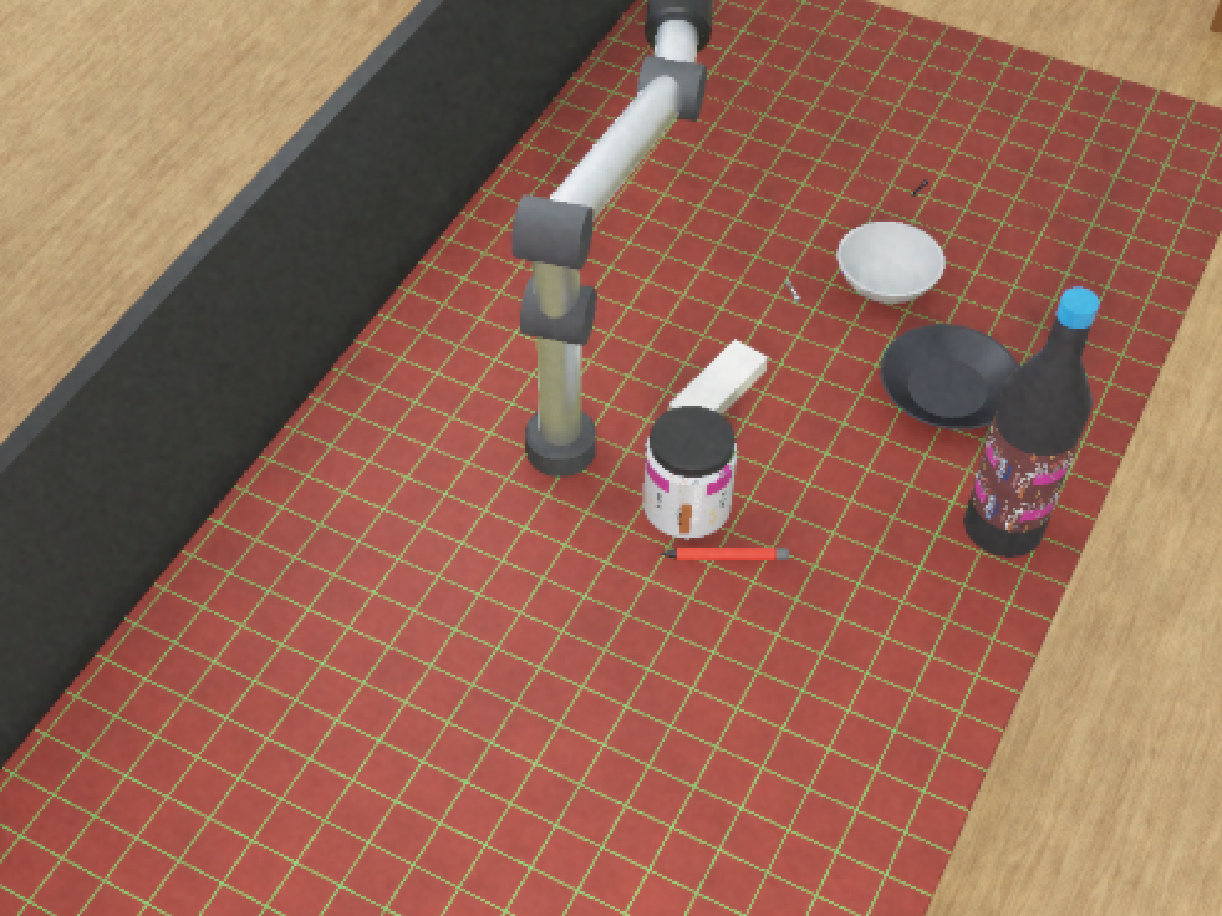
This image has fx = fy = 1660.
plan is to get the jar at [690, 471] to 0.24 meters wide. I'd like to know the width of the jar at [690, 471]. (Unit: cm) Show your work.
Depth ≈ 151.5 cm
Edge pixels: (644, 469), (731, 473)
Size in the image = √((731 − 644)² + (473 − 469)²) = 87 px
Real size = depth × size in the image / focal length = 151.5 × 87 / 1660 = 7.9 cm
